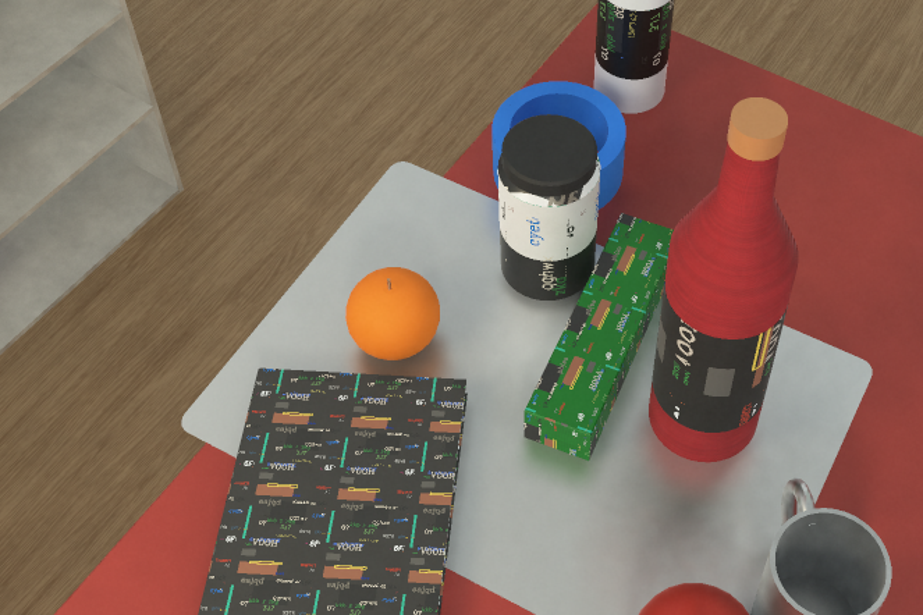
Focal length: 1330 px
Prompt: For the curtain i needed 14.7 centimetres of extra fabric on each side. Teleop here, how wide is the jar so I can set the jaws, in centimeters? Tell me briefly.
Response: 6.8 cm

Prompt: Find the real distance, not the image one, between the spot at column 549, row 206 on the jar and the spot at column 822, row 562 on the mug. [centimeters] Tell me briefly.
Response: Just about 28.6 cm.

